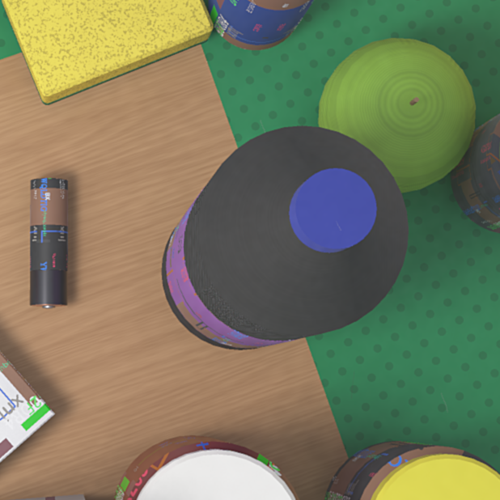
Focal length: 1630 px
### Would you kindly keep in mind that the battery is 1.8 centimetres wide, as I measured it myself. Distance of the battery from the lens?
78.6 centimetres

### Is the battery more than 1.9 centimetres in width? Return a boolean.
false

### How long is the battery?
6.3 centimetres

